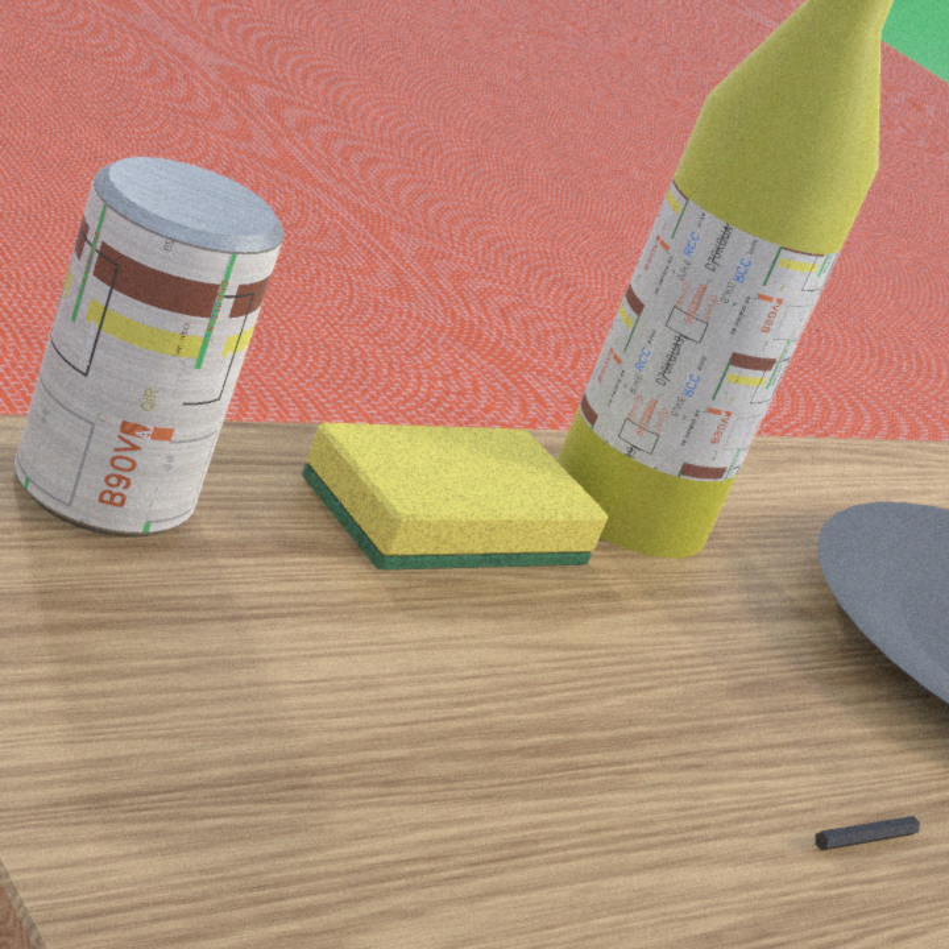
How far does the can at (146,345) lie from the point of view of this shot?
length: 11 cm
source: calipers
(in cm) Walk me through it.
Physical size = 11.0 cm (from the question)
Edges: (89, 530), (200, 167)
Size in pixels = √((200 - 89)² + (530 - 167)²) = 380 px
Focal length ≈ 1940 px
Depth = focal length × physical size / size in pixels = 1940 × 11.0 / 380 = 56.2 cm
